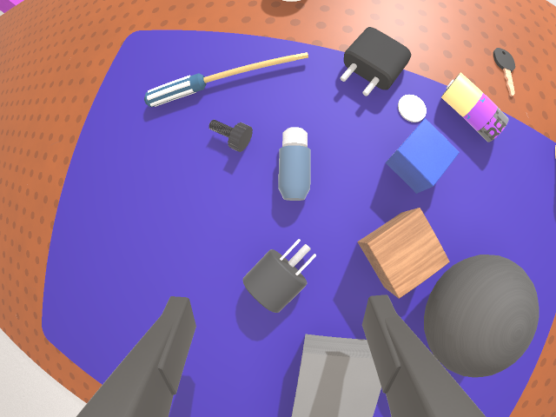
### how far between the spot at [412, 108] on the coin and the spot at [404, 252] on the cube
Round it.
I get 11 cm.

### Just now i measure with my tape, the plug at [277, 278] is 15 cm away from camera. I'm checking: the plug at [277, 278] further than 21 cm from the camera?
No.

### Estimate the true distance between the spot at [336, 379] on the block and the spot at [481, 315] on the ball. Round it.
I get 9 cm.

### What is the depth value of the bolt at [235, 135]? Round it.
The depth is 17 cm.

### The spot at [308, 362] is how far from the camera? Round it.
The camera is 14 cm from the spot at [308, 362].

